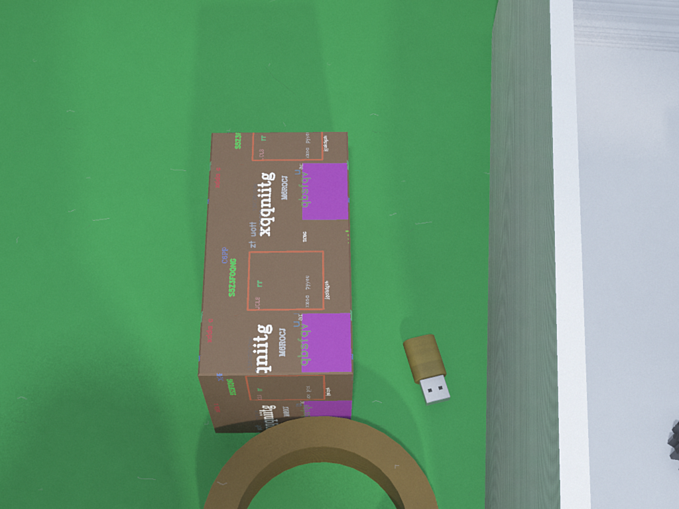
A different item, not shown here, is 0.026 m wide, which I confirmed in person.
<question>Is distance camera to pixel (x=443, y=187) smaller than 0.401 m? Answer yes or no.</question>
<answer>No.</answer>
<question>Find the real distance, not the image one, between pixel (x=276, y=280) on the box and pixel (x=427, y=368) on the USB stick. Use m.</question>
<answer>Roughly 0.097 m.</answer>
